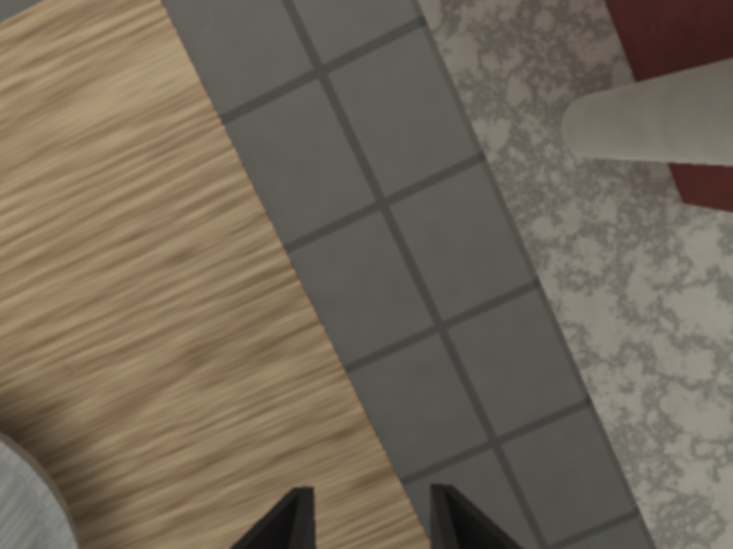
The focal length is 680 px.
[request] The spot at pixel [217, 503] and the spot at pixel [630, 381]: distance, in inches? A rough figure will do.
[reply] approx. 39 inches
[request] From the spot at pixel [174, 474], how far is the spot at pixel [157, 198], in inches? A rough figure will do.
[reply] approx. 3 inches
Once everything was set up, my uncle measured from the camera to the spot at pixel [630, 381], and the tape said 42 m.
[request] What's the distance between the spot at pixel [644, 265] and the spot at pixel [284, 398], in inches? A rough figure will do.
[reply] approx. 38 inches
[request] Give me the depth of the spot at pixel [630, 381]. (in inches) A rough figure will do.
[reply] That 42 m doesn't fit this picture. I'd estimate 42 inches.
